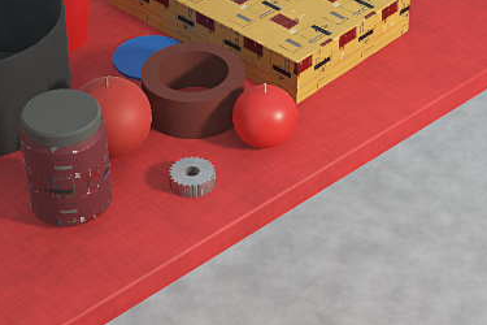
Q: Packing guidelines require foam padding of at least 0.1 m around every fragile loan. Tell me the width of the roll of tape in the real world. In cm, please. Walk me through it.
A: Depth ≈ 132.4 cm
Endpoints: (142, 90), (244, 90)
Apparent span = 244 − 142 = 102 px
Focal length ≈ 1290 px
True span = depth × apparent span / focal length = 132.4 × 102 / 1290 = 10.5 cm
